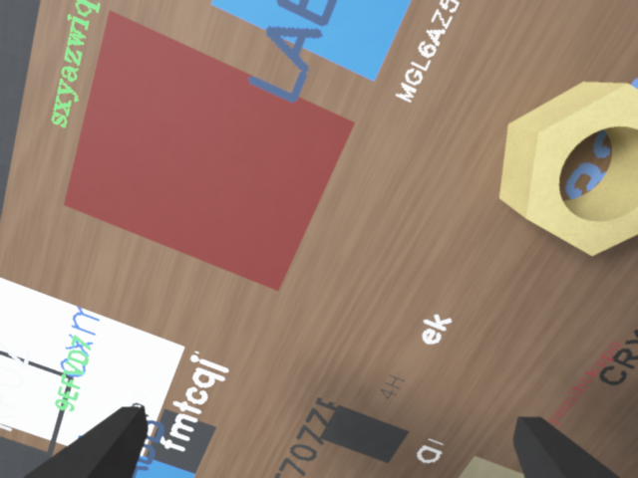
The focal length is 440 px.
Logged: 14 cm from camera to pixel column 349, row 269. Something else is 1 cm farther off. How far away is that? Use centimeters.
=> 15 cm
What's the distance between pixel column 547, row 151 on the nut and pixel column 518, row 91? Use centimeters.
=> 2.4 cm
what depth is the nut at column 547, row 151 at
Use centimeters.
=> 10.6 cm
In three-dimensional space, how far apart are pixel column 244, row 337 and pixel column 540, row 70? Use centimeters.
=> 12 cm
